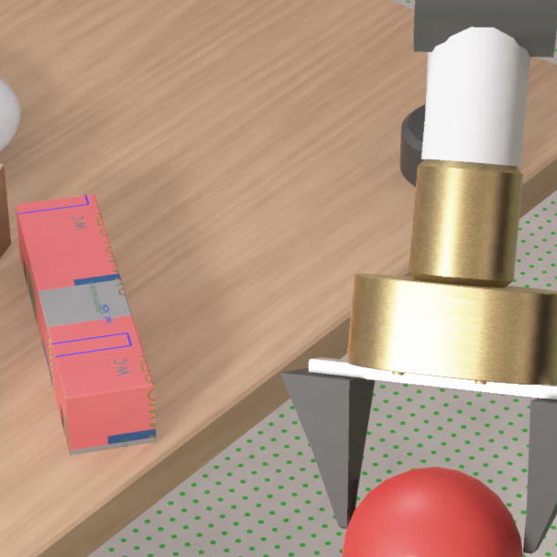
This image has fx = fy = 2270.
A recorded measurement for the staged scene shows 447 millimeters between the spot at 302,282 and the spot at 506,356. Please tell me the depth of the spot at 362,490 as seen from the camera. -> Depth: 2169 millimeters.
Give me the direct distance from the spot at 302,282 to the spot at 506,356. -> I get 447 millimeters.
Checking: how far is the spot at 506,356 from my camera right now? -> 893 millimeters.
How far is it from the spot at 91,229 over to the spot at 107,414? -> It comes to 150 millimeters.
